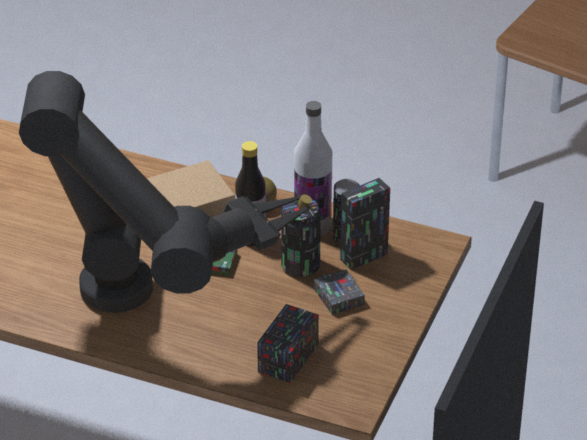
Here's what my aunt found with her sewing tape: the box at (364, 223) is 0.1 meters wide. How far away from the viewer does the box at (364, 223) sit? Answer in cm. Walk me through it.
Real size ~ 10.0 cm (from the question)
Opposite edges: (340, 223), (388, 224)
Apparent size = sqrt((388 - 340)**2 + (224 - 223)**2) = 48 px
Focal length ~ 1970 px
Distance from the camera = focal length * real size / apparent size = 1970 * 10.0 / 48 = 410.4 cm
